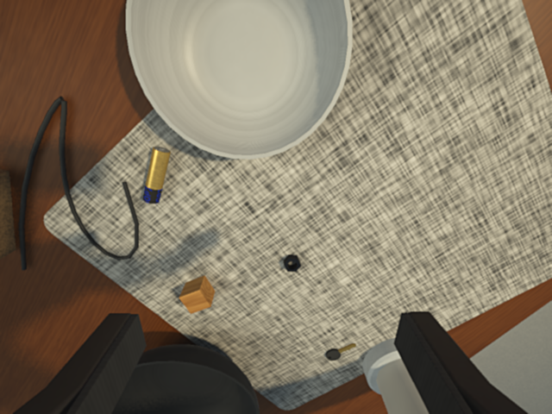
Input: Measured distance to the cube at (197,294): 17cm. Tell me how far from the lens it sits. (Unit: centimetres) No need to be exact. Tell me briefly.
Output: Depth: 17cm.
